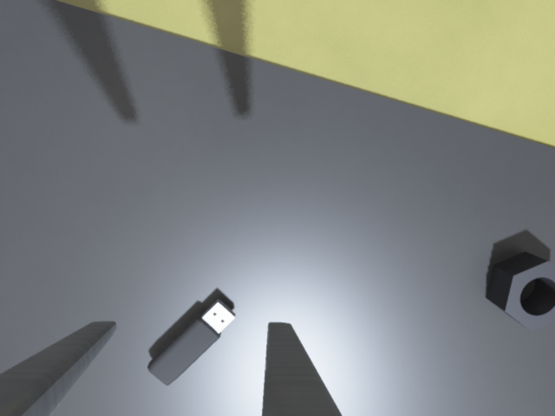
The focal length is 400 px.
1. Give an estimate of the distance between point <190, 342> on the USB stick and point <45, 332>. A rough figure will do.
7 cm
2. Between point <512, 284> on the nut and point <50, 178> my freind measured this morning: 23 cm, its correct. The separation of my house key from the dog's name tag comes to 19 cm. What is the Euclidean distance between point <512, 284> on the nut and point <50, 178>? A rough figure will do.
23 cm
